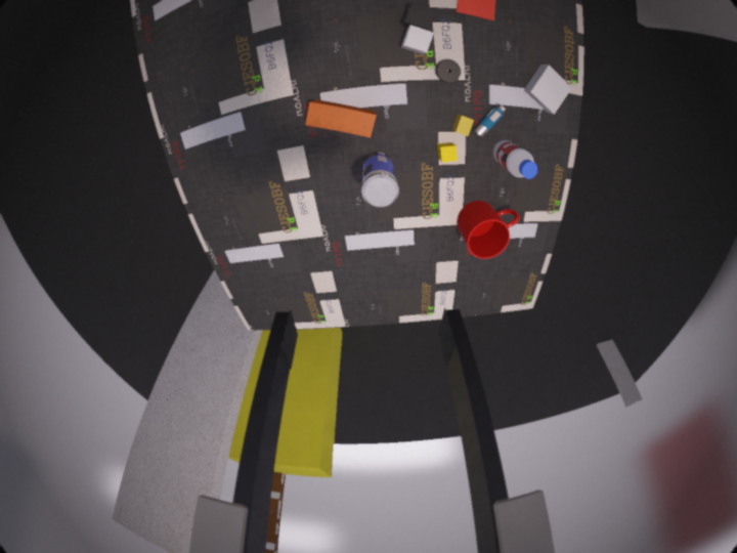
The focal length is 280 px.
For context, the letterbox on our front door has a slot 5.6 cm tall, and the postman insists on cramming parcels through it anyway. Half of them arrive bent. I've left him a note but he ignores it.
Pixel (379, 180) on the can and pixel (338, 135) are 15.6 cm apart.
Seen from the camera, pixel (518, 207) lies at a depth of 54.1 cm.
